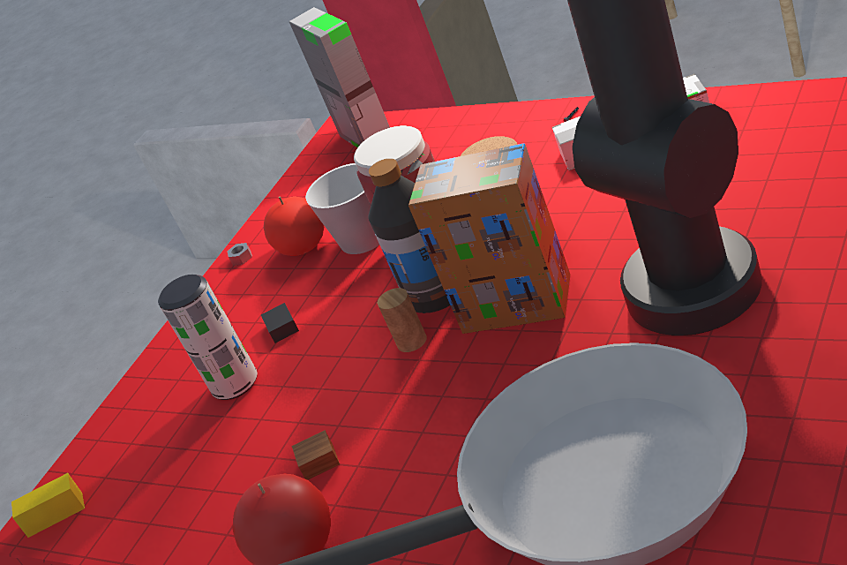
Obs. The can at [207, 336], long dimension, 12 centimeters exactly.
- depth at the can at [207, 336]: 108 centimeters
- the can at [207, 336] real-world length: 12 centimeters
